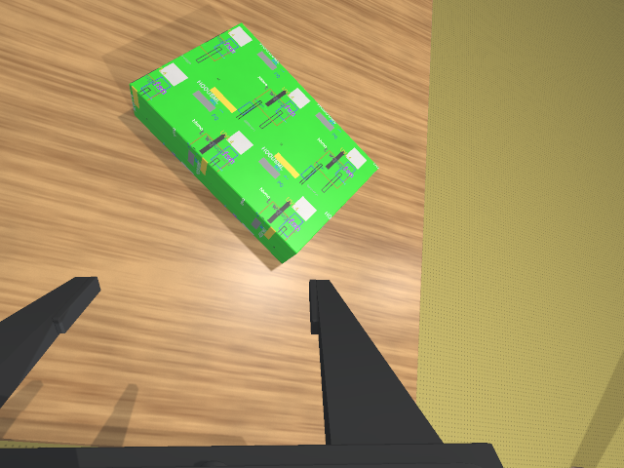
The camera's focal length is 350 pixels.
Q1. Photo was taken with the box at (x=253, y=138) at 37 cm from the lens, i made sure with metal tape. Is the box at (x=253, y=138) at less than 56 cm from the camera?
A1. Yes.

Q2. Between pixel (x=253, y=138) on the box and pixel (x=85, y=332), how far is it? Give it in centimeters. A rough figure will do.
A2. Straight line: 24 cm.

